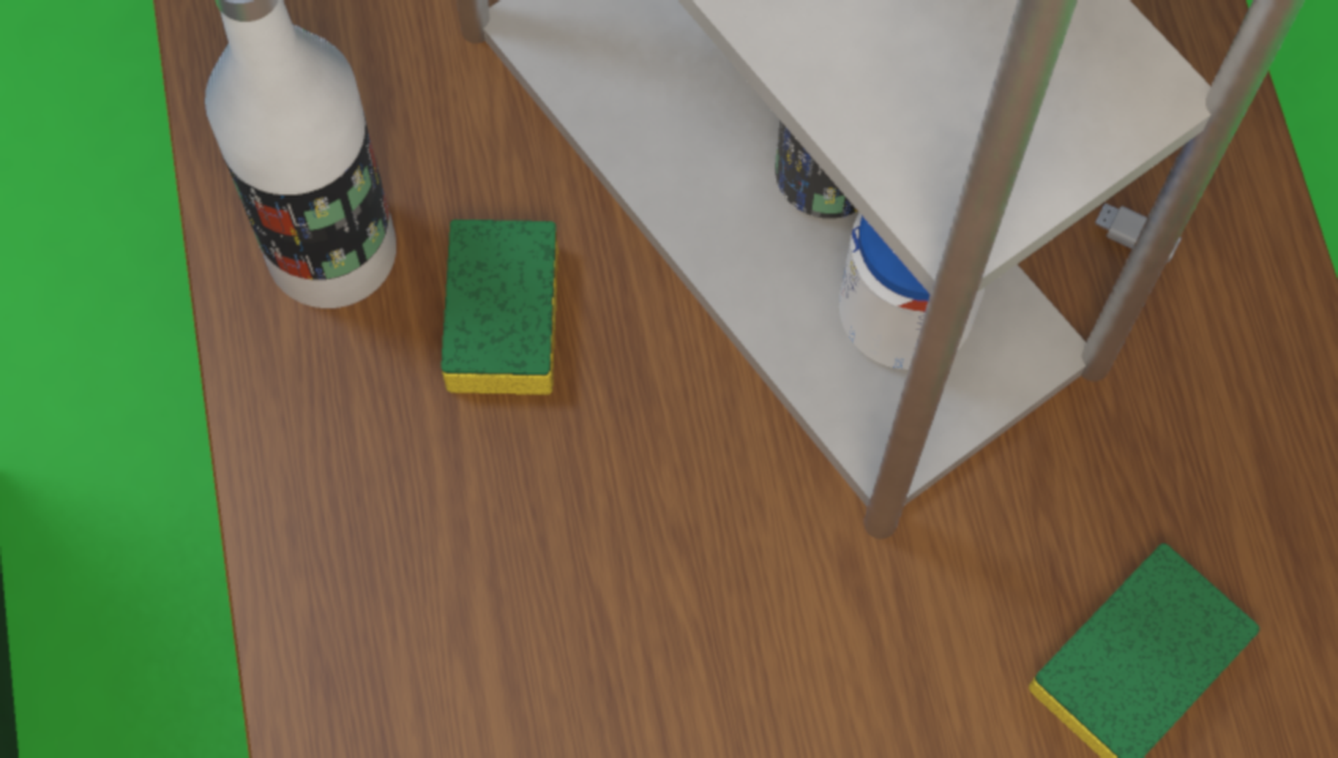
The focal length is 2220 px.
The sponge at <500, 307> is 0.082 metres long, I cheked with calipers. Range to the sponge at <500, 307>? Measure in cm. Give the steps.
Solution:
True size ≈ 8.2 cm, as given
Endpoints: (496, 392), (503, 220)
Size in the image = √((503 - 496)² + (392 - 220)²) = 172 px
Distance from the camera = focal length × true size / size in the image = 2220 × 8.2 / 172 = 105.8 cm
